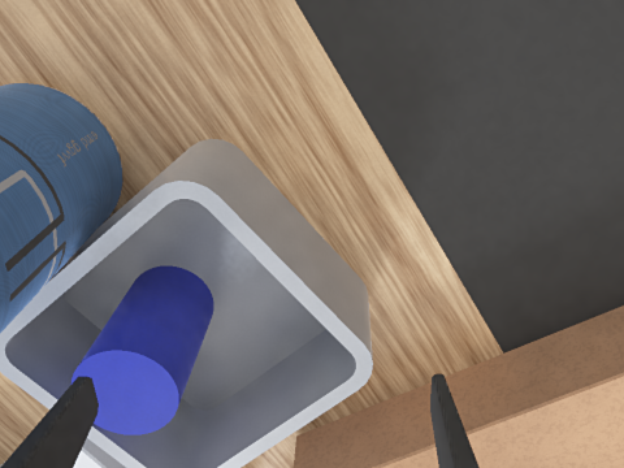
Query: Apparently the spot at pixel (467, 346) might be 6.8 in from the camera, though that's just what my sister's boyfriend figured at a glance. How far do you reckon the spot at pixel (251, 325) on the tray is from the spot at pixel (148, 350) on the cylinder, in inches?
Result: About 2.3 in.
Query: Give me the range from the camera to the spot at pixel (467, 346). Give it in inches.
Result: About 8.9 in.
